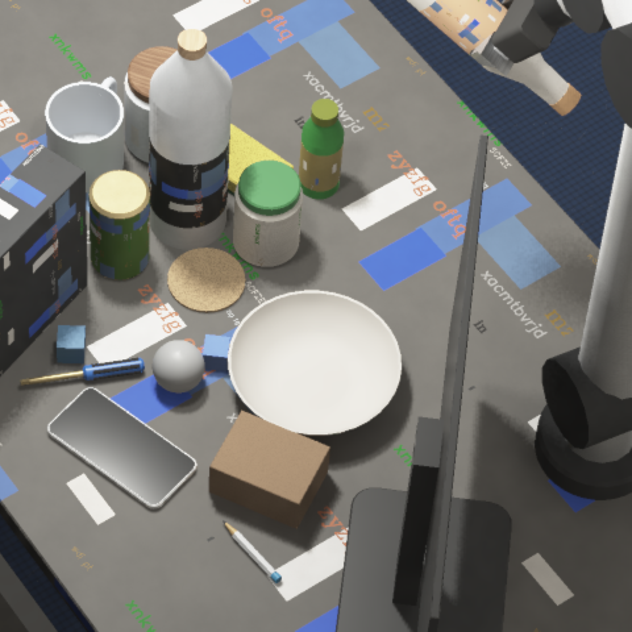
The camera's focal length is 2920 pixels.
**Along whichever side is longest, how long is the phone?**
Approximately 0.15 m.

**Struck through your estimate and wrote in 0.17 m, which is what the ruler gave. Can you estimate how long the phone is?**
That's given as 0.17 m.

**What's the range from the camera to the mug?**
The depth is 3.69 m.

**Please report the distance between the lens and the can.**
The camera is 3.48 m from the can.

